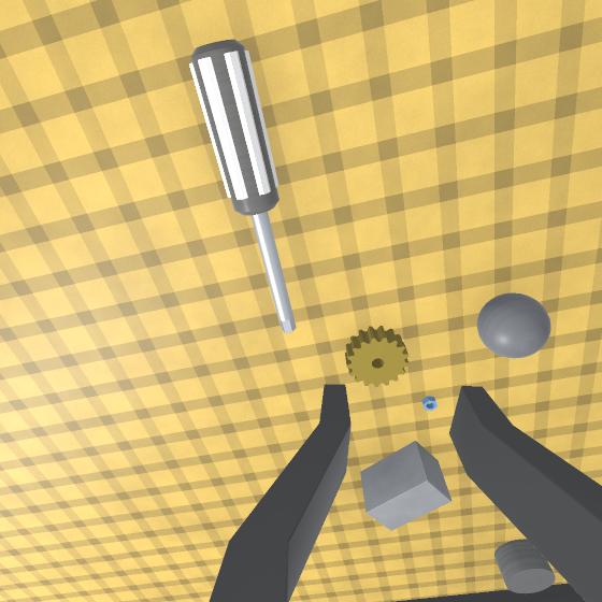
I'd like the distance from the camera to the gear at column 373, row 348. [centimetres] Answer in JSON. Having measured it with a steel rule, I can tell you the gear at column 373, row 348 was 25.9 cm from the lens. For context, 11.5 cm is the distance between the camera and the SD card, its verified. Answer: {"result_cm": 25.9}
